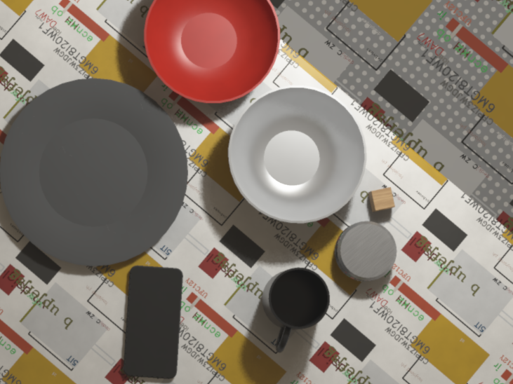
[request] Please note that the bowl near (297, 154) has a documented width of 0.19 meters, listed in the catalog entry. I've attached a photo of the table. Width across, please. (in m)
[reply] 0.19 meters
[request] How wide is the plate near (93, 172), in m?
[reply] 0.26 meters
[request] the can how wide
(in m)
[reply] 0.09 meters
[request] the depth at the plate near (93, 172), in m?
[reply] 3.48 meters
